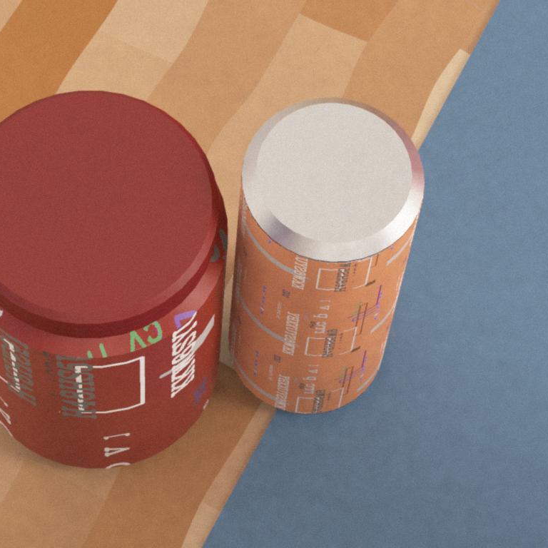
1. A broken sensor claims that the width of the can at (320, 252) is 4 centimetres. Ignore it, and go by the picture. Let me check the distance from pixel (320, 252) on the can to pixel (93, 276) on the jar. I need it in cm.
6.5 centimeters
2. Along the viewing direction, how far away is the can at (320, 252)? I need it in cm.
62.8 centimeters
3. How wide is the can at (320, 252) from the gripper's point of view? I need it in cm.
5.2 centimeters
